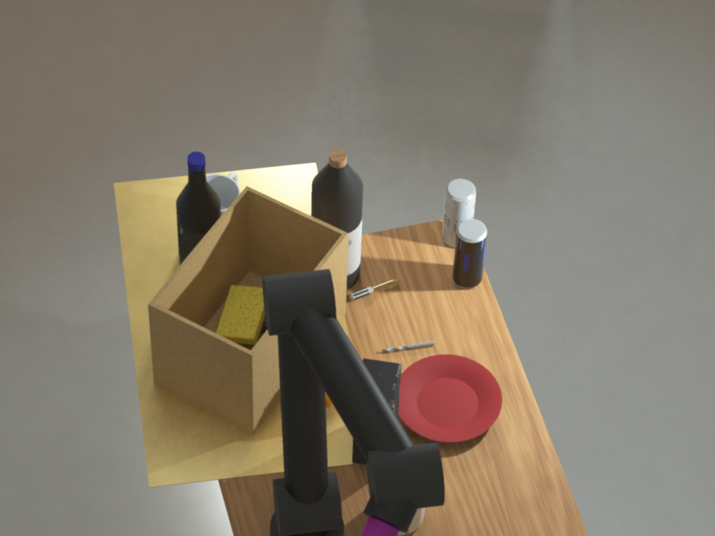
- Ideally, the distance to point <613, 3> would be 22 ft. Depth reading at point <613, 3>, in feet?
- roughly 18.3 ft
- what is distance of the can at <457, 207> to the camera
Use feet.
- roughly 13.6 ft
